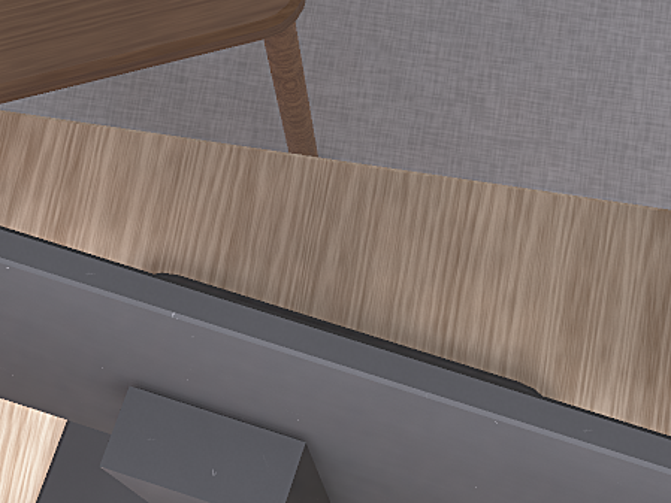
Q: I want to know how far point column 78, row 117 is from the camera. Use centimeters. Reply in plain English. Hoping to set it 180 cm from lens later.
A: Around 171.9 cm.
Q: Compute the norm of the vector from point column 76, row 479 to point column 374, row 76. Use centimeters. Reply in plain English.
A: That's roughly 102.4 cm.
